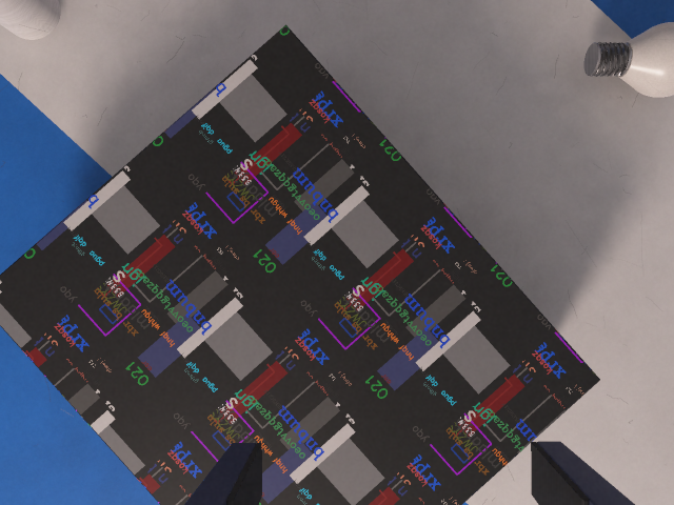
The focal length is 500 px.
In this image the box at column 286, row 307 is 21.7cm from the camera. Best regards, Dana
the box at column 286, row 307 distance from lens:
21.7cm
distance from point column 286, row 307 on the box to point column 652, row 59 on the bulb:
21.6cm
